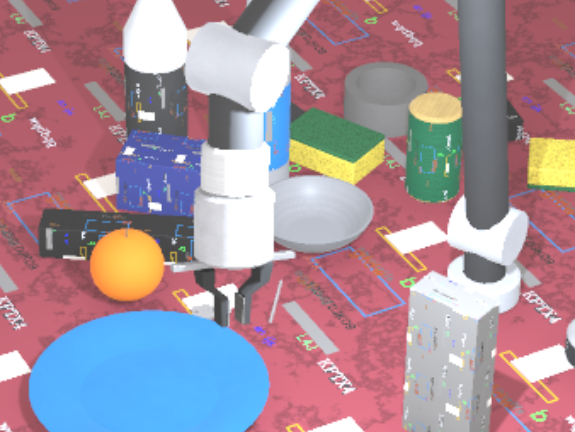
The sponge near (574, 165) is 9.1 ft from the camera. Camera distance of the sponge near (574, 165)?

The answer is 9.1 ft.

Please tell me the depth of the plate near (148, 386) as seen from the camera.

The depth is 8.1 ft.

